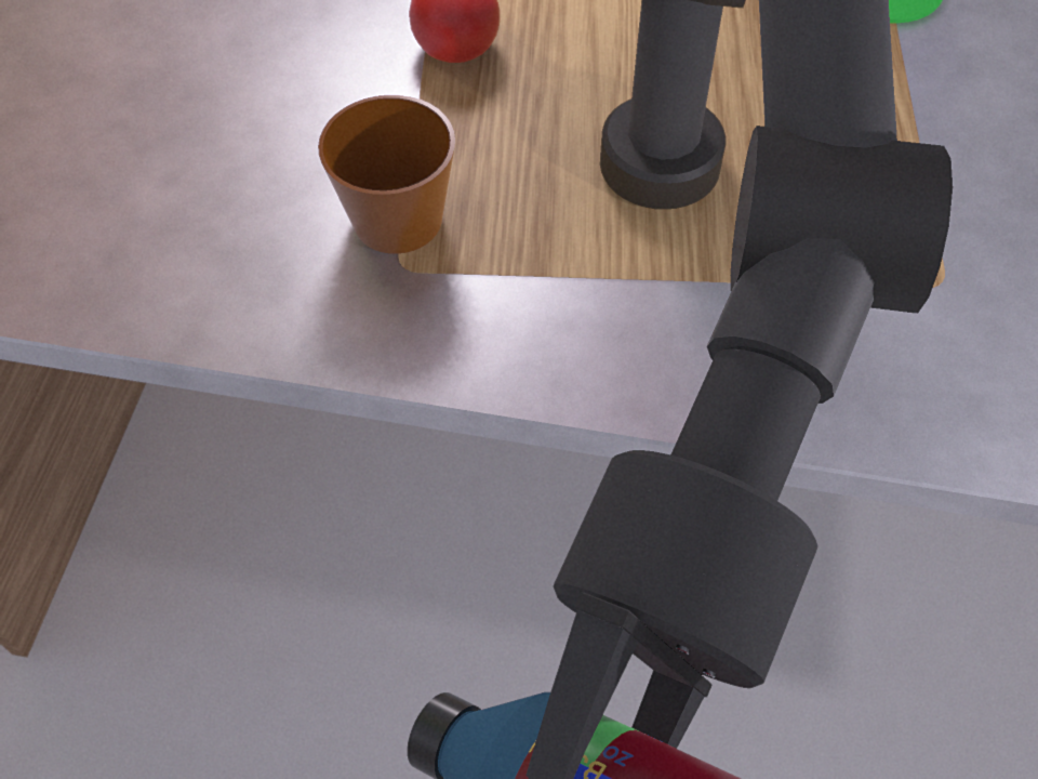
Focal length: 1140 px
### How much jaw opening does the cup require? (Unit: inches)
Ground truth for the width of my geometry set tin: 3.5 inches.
Around 3.4 inches

